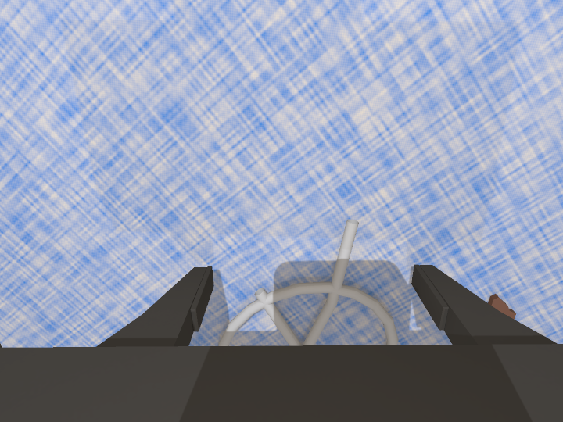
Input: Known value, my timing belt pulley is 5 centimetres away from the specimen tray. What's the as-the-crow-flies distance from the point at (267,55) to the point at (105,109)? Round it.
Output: About 6 centimetres.
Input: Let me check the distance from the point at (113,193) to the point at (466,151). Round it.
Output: About 13 centimetres apart.
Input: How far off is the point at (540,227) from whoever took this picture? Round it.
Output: Maybe 13 centimetres.
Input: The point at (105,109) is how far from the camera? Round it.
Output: I'd estimate 13 centimetres.
